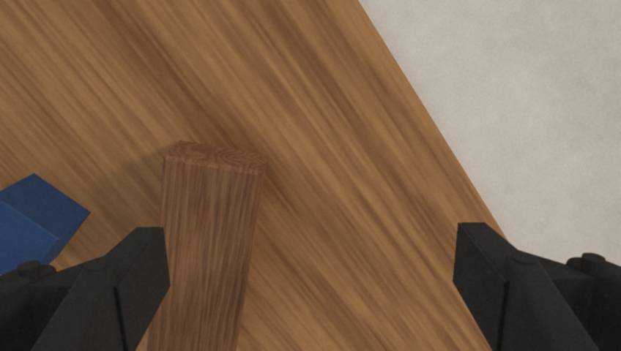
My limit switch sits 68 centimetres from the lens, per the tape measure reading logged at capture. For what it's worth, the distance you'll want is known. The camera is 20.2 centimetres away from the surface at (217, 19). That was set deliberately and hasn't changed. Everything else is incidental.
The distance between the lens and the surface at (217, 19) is 20.2 centimetres.
